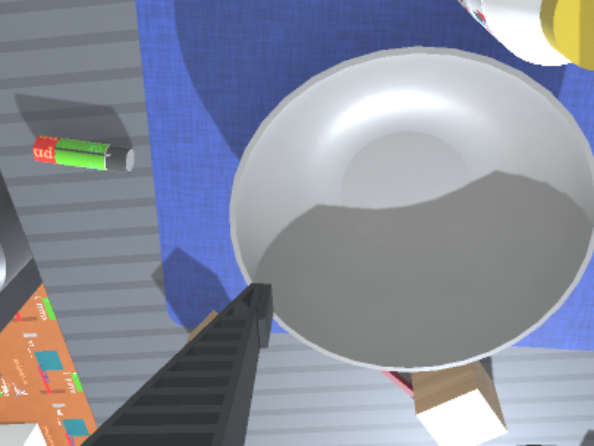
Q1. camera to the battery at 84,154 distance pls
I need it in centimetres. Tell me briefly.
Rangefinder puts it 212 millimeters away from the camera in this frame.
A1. 21.2cm from the camera.

